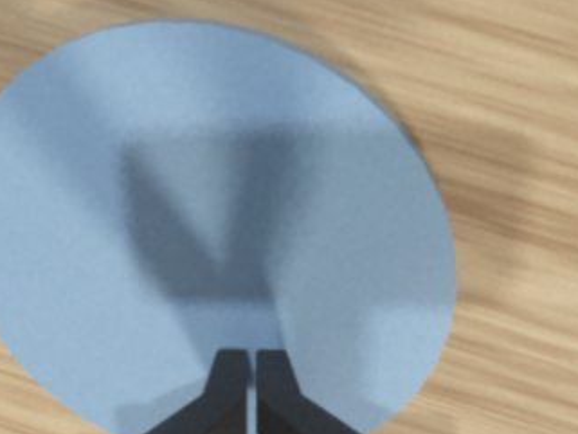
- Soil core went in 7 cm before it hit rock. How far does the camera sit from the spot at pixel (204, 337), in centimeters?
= 14.2
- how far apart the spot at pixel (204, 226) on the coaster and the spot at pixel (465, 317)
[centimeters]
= 5.3
